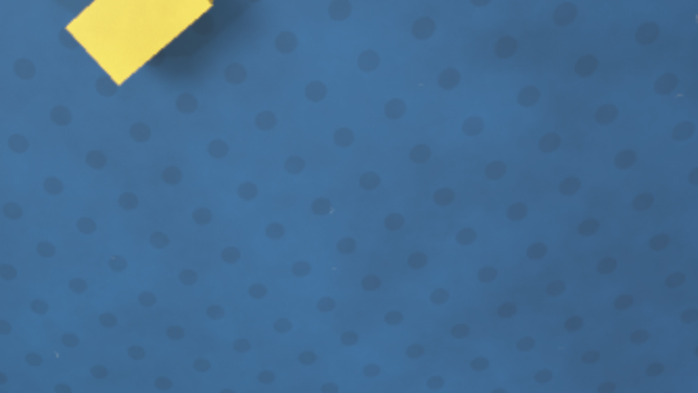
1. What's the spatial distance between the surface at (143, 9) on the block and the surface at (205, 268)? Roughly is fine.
19 centimeters
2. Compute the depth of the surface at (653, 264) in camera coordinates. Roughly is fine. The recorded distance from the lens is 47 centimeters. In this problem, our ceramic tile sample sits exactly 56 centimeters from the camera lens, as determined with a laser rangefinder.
47 centimeters
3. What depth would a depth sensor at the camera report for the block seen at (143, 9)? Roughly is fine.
28 centimeters
